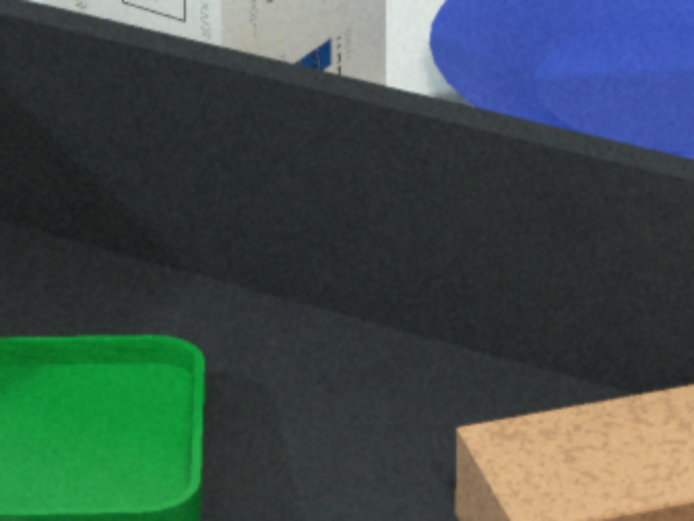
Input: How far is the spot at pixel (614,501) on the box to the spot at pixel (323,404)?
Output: It's about 11.6 cm.
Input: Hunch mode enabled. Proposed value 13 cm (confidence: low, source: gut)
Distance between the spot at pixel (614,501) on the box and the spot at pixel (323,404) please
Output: They're about 11.6 cm apart.
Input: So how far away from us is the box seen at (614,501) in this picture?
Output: It's roughly 73.6 cm from the lens.
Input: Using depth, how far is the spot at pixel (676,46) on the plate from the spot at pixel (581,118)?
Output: About 6.2 cm apart.
